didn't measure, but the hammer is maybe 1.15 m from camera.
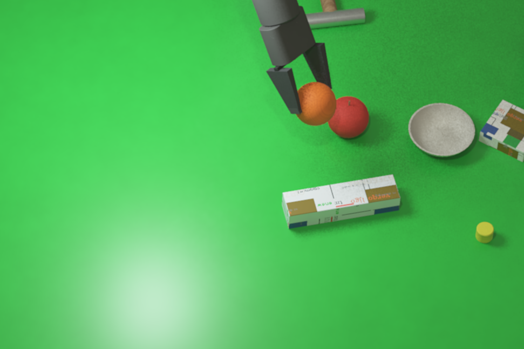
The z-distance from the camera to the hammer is 4.35 m.
